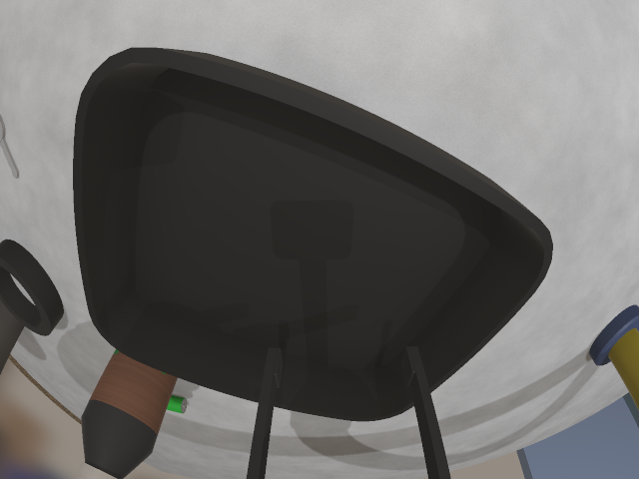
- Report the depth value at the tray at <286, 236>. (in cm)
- 15.4 cm
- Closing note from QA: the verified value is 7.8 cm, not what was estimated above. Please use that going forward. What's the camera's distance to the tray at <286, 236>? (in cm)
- 7.8 cm
